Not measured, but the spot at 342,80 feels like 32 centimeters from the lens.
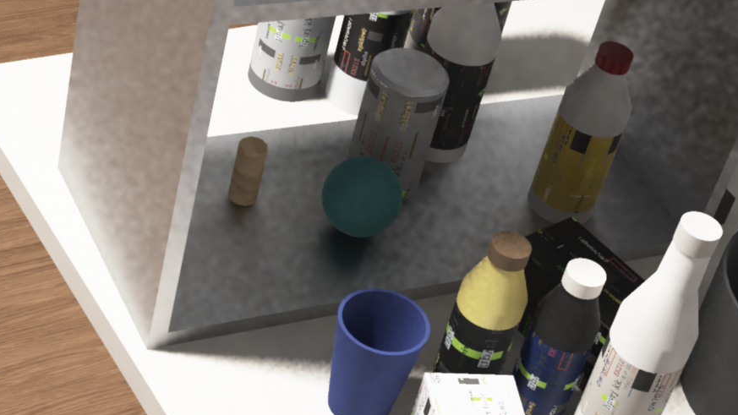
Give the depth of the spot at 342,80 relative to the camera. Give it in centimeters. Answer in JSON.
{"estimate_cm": 154.6}

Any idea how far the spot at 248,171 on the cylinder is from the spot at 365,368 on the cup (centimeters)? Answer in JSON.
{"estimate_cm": 24.1}

